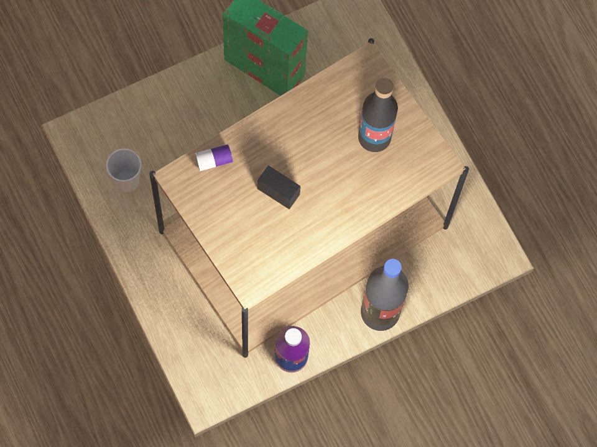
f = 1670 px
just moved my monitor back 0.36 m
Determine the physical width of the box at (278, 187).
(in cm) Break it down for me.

Distance from the camera ≈ 291.9 cm
Opposite edges: (271, 197), (285, 176)
Size in pixels = √((285 − 271)² + (197 − 176)²) = 25 px
Real size = distance from the camera × size in pixels / focal length = 291.9 × 25 / 1670 = 4.4 cm
